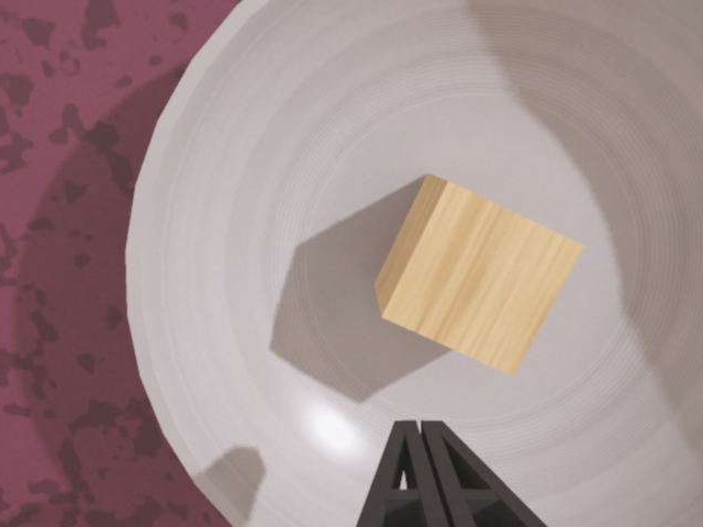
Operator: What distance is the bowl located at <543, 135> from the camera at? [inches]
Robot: About 6.2 inches.
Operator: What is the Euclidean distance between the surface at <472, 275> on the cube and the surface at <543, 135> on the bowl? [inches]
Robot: About 1.8 inches.
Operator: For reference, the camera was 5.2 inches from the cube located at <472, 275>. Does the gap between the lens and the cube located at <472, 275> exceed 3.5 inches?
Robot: Yes.
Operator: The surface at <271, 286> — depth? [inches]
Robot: About 6.2 inches.
